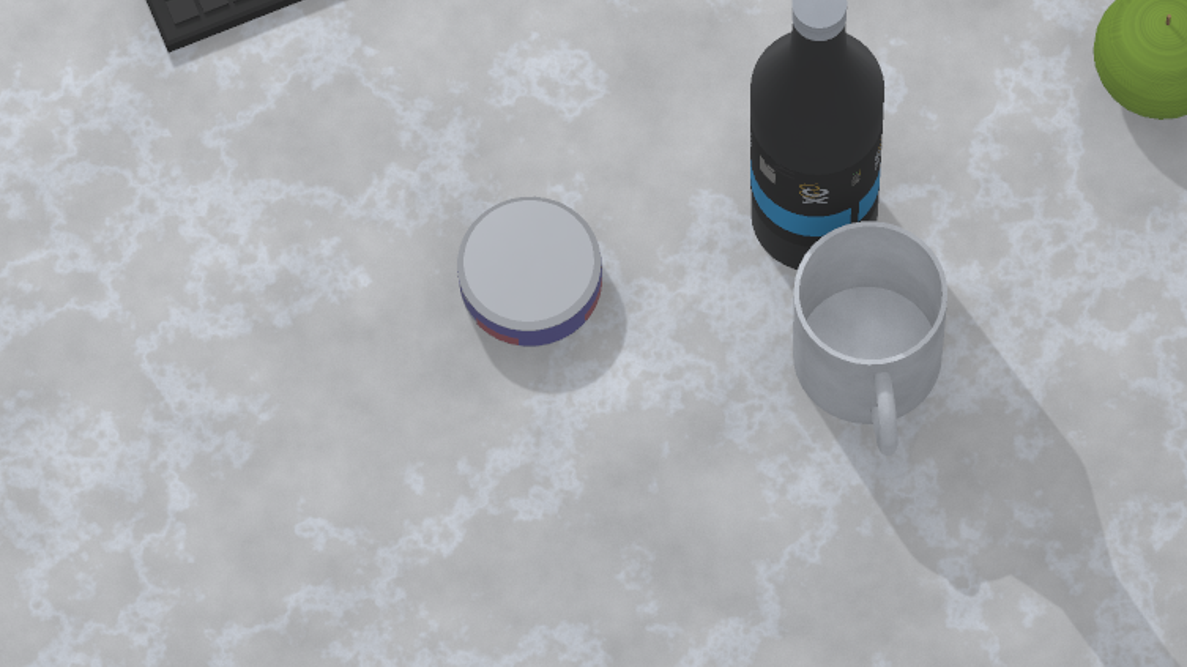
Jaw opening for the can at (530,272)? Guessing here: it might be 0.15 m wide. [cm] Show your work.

Distance from the camera ≈ 296.9 cm
Opposite edges: (457, 272), (601, 272)
Apparent size = 601 - 457 = 144 px
Focal length ≈ 5040 px
Actual size = distance from the camera · apparent size / focal length = 296.9 · 144 / 5040 = 8.5 cm
